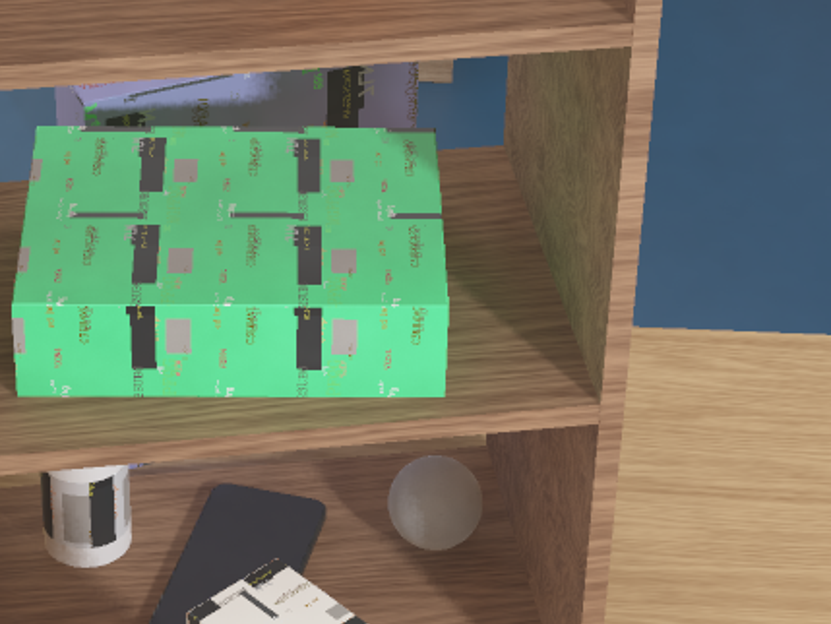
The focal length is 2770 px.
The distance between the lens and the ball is 1.64 metres.
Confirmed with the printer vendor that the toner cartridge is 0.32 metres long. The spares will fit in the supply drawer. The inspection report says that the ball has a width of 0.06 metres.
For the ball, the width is 0.06 metres.
